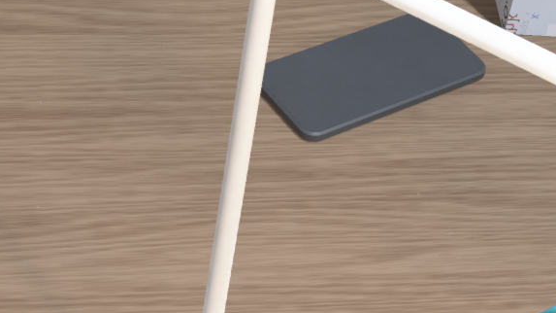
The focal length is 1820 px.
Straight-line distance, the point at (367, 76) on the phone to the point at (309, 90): 0.044 metres.
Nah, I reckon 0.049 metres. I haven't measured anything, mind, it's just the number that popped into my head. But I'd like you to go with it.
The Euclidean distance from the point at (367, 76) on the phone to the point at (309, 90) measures 0.044 metres.
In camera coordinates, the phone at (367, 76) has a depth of 1.188 metres.
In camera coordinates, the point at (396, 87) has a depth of 1.184 metres.
